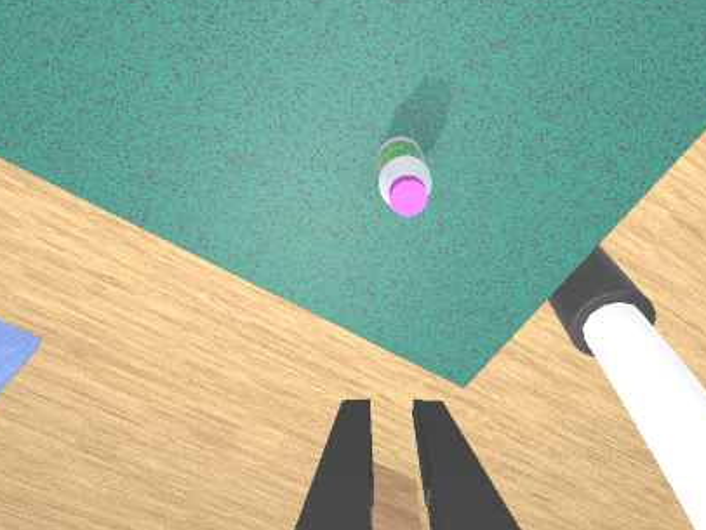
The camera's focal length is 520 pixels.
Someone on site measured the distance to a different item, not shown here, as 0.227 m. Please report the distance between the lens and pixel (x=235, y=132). The camera is 0.502 m from pixel (x=235, y=132).
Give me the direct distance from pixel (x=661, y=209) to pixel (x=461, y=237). I get 1.21 m.
